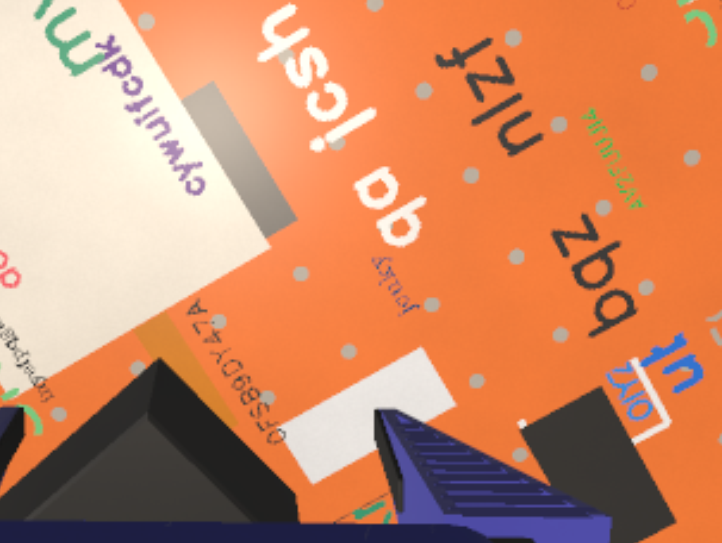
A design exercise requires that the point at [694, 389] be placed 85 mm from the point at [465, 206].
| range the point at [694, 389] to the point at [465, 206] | 67 mm |
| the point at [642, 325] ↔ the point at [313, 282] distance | 72 mm |
